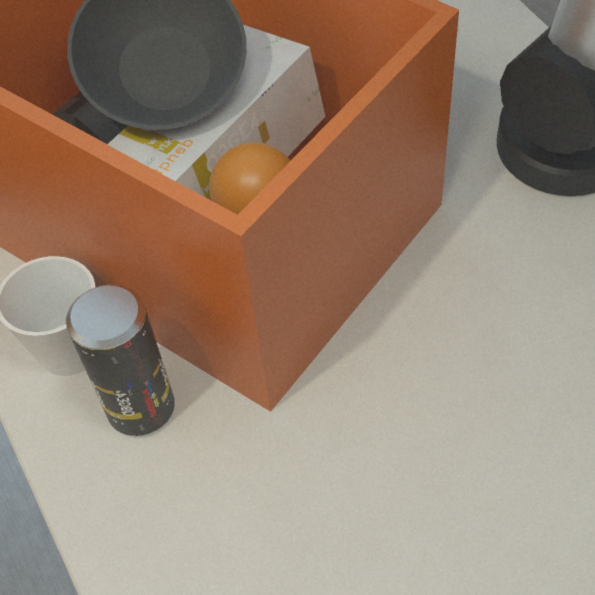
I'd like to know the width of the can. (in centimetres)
5.1

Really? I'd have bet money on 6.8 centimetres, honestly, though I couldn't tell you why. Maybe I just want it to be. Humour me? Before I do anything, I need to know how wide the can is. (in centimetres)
5.1

